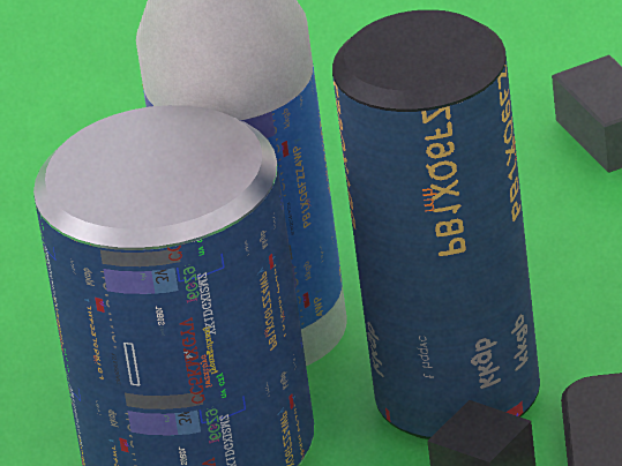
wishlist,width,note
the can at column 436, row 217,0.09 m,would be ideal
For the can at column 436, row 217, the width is 0.05 m.
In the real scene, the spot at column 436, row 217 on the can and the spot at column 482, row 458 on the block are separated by 0.08 m, point to point.
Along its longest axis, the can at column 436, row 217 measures 0.13 m.
